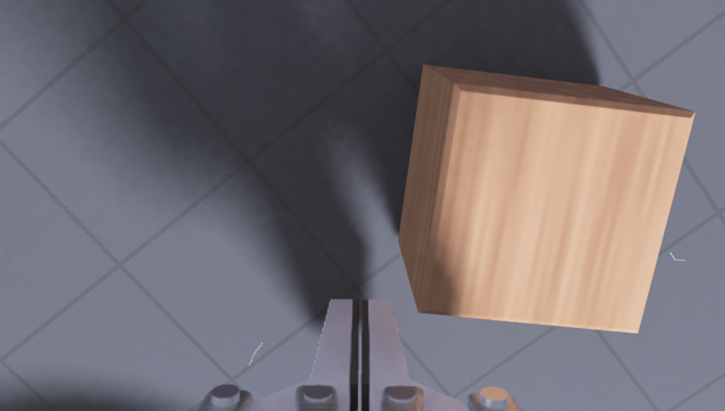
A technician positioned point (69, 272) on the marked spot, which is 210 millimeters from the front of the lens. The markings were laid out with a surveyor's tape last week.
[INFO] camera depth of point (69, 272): 210 millimeters
